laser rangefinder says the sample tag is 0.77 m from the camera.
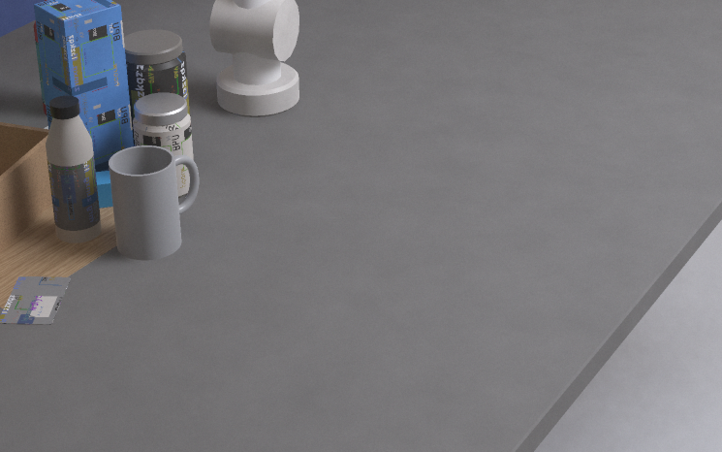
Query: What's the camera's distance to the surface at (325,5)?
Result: 2.17 m, roughly.
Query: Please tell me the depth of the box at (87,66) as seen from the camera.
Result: It's roughly 1.63 m from the lens.
